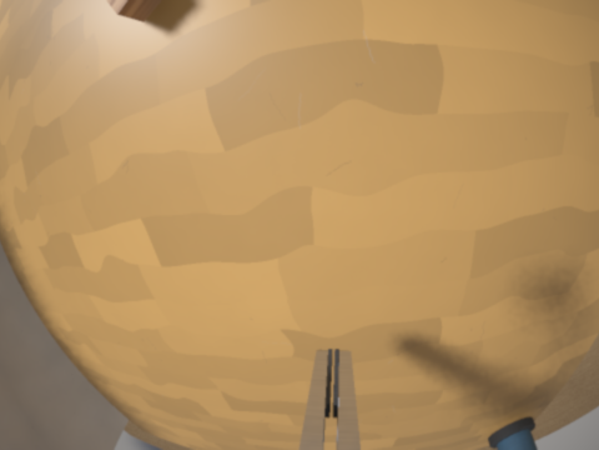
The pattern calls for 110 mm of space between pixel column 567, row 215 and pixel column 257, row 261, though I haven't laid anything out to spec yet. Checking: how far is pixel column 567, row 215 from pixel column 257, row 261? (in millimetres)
My estimate is 215 mm.
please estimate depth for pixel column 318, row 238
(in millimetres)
The camera is 149 mm from pixel column 318, row 238.
